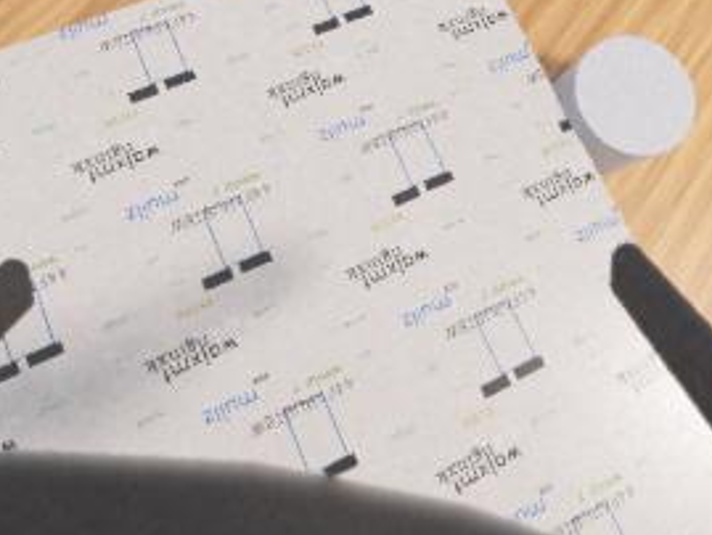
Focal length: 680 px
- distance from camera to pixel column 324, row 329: 17.6 centimetres
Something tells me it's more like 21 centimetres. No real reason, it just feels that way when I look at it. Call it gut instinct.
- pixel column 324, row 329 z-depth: 17.6 centimetres
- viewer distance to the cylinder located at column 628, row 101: 18.4 centimetres
